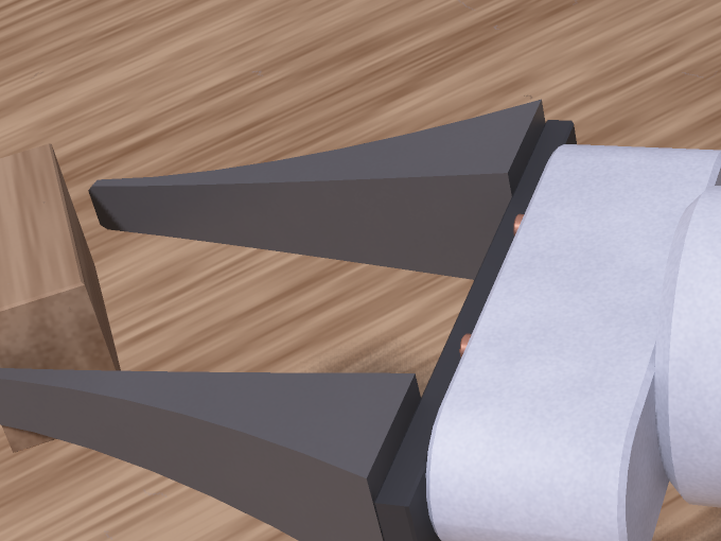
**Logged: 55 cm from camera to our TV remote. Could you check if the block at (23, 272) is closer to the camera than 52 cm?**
Yes.

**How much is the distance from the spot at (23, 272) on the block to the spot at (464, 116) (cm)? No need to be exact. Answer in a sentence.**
They're about 35 cm apart.

